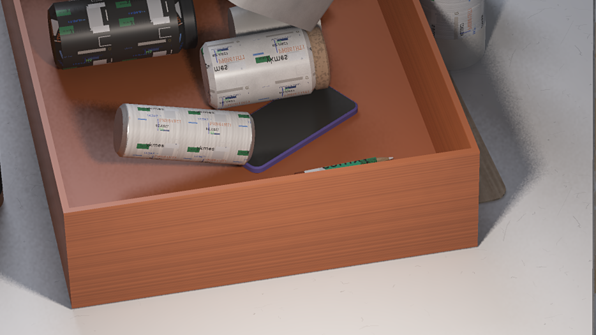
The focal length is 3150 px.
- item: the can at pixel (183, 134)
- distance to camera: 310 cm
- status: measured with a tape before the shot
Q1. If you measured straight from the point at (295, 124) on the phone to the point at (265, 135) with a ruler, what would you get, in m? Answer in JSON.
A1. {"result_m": 0.04}

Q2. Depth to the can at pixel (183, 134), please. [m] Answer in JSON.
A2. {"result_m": 3.1}

